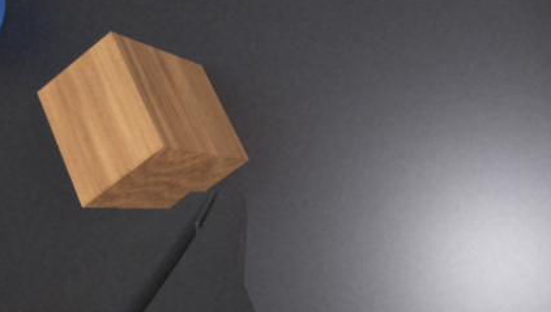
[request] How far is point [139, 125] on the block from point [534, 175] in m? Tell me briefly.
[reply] Around 0.135 m, point to point.
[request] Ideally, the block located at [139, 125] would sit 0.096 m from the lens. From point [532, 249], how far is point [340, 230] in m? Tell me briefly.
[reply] 0.071 m or so.
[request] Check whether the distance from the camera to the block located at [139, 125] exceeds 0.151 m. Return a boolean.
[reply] true
